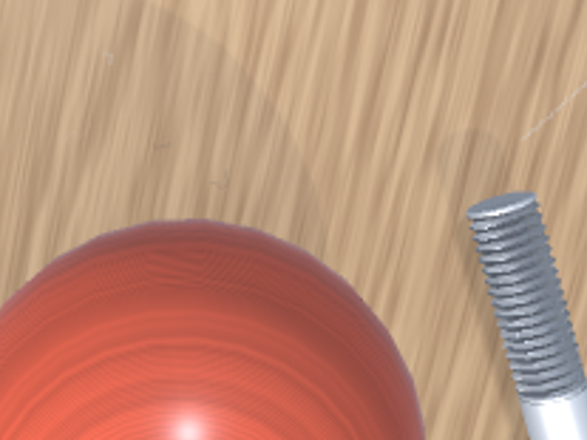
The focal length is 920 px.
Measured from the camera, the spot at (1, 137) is 6.1 inches away.
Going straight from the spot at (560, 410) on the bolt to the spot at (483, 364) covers 0.7 inches.
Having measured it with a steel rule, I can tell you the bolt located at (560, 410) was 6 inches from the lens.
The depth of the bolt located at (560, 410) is 6 inches.
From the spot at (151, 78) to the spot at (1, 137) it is 1.1 inches.
